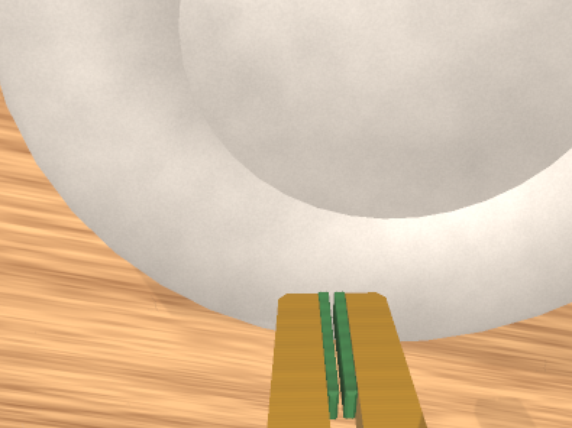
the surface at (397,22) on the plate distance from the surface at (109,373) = 18.4 centimeters
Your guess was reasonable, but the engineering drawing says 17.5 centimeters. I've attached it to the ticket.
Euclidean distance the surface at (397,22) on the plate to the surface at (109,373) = 17.5 centimeters
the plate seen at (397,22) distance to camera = 18.3 centimeters
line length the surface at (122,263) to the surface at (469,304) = 11.8 centimeters
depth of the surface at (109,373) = 27.6 centimeters
